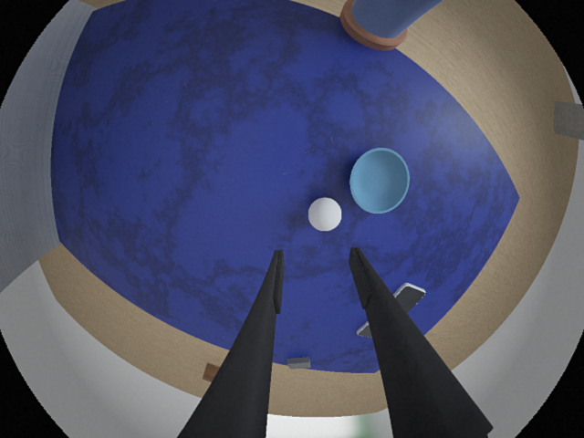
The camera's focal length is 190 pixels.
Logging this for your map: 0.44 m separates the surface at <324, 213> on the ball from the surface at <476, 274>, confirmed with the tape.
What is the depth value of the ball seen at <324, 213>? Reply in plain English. The z-distance from the camera to the ball seen at <324, 213> is 0.208 m.
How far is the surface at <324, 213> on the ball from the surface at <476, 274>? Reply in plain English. Straight-line distance, the surface at <324, 213> on the ball to the surface at <476, 274>: 0.44 m.
